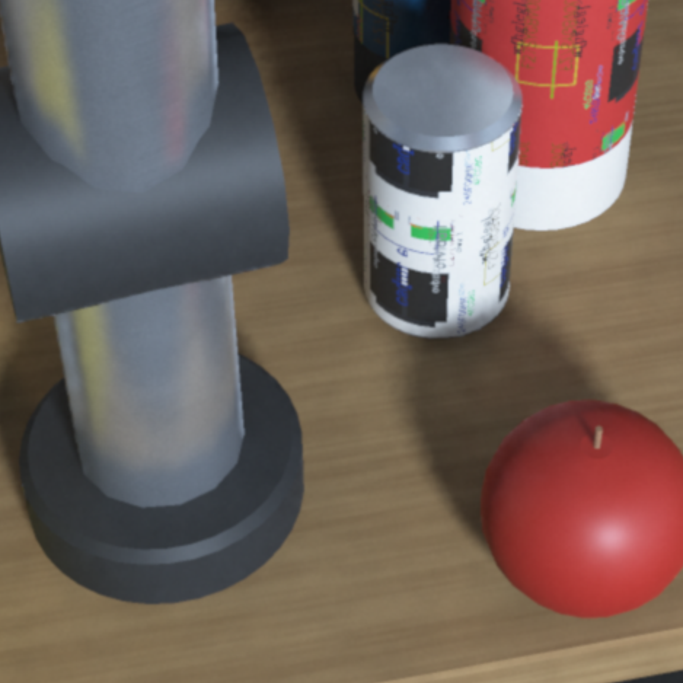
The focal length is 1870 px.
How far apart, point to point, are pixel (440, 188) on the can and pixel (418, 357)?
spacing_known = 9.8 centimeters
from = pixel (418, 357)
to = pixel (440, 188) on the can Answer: 9.8 centimeters
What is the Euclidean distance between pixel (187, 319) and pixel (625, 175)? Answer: 31.6 centimeters
